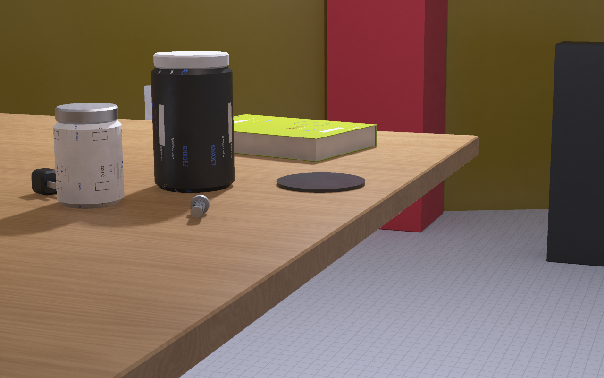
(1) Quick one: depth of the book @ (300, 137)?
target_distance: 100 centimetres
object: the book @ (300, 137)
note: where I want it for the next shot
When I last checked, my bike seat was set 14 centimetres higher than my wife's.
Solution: Roughly 132 centimetres.
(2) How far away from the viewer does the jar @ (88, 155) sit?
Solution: Roughly 103.3 centimetres.
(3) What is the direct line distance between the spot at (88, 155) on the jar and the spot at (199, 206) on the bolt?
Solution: Roughly 13.3 centimetres.
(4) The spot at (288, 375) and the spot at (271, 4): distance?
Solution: Roughly 188.8 centimetres.
